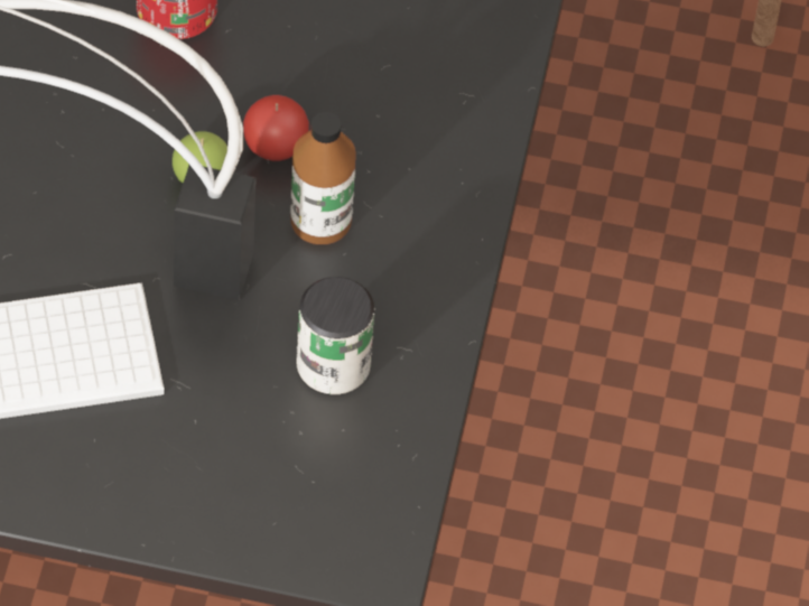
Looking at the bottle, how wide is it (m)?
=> 0.06 meters
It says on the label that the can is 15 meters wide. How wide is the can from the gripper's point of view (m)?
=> 15 meters can't be right. It looks like about 0.07 meters.
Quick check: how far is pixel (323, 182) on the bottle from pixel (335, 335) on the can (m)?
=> 0.18 meters
